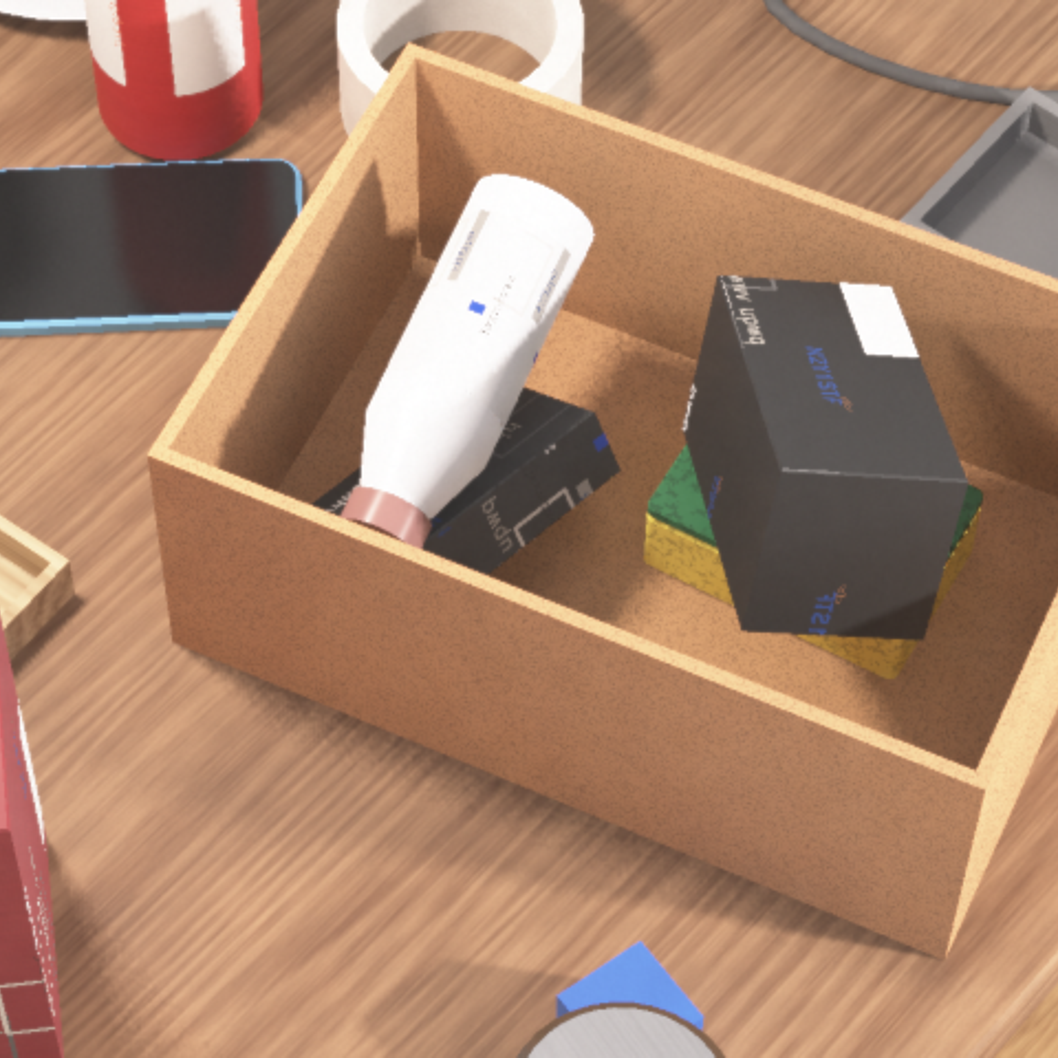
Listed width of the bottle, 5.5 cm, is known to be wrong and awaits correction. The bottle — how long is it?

13.8 cm.

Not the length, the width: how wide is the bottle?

4.4 cm.

